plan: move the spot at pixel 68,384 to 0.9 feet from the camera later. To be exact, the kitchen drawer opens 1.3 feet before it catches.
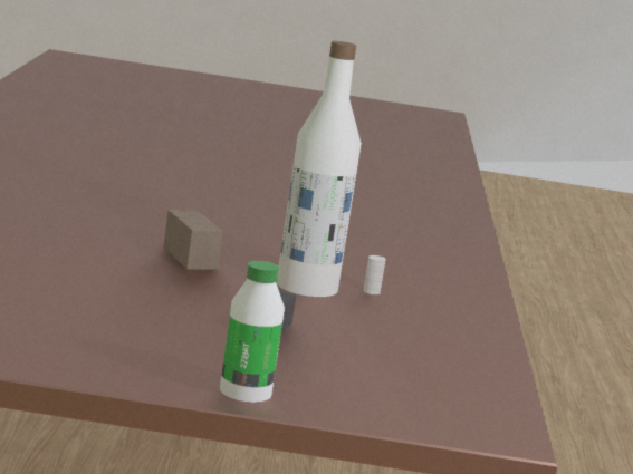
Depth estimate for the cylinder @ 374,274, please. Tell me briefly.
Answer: Roughly 6.1 feet.
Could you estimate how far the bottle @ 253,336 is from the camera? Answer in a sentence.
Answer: Its depth is about 4.8 feet.
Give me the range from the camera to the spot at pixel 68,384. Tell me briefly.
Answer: 4.7 feet, roughly.
